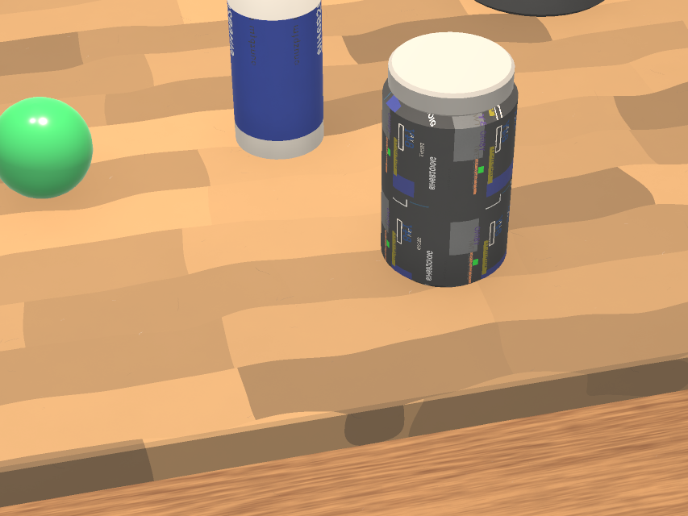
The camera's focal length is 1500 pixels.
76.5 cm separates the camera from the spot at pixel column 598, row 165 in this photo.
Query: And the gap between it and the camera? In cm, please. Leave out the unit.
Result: 76.5
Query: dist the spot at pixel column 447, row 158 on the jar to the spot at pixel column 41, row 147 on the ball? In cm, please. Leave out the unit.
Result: 20.2
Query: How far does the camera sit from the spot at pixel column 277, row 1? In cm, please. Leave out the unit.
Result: 71.5
